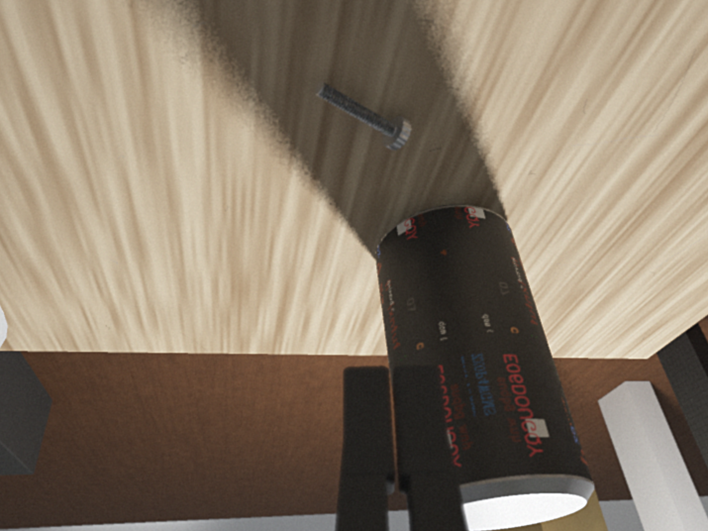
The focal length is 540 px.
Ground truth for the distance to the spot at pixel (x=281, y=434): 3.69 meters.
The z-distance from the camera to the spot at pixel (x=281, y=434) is 3.69 meters.
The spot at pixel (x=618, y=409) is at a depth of 3.44 meters.
